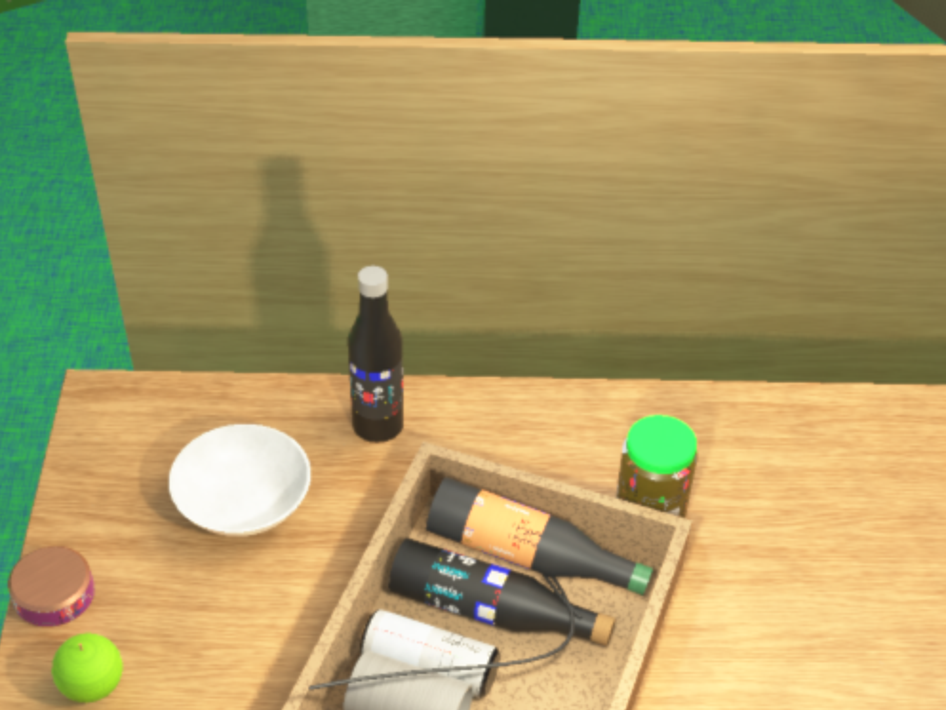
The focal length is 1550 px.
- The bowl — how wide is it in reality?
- about 15 cm
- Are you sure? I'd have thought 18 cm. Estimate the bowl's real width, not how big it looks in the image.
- about 15 cm
